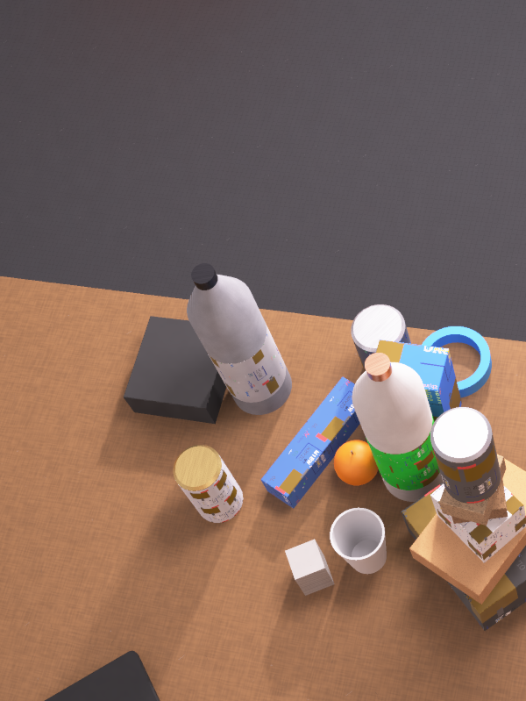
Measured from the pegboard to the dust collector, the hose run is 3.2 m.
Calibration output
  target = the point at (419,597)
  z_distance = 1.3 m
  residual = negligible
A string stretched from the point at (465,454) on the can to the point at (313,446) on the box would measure 0.3 m.
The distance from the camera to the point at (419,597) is 1.3 m.
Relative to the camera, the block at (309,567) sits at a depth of 1.3 m.
